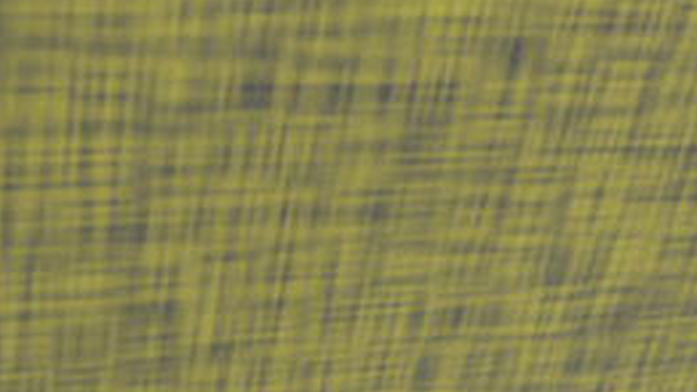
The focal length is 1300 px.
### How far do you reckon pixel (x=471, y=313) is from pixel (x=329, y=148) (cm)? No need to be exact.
4 cm

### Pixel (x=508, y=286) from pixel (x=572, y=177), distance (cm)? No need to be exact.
2 cm

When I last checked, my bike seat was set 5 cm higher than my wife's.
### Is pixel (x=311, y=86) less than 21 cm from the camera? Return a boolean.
True

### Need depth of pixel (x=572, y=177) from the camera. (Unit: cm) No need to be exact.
20 cm

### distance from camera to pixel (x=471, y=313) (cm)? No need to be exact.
20 cm

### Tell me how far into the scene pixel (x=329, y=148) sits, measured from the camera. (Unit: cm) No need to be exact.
18 cm

